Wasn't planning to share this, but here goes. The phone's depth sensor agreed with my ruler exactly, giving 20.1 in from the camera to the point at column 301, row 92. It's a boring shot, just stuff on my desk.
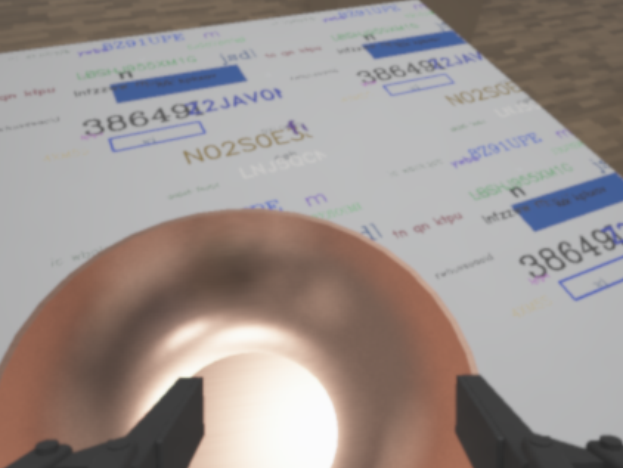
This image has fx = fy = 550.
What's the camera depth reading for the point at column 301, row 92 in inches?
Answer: Using the given value, 20.1 in.
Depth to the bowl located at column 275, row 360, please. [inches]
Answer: That's 12.6 in.
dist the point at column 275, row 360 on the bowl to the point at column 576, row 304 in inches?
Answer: It comes to 8.2 in.
